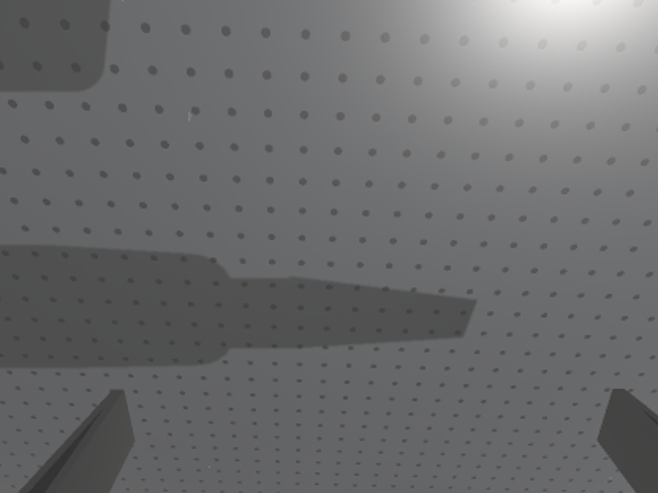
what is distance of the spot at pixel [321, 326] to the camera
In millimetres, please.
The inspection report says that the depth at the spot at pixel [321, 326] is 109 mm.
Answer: 109 mm
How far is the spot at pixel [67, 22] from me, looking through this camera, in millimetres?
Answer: about 71 mm
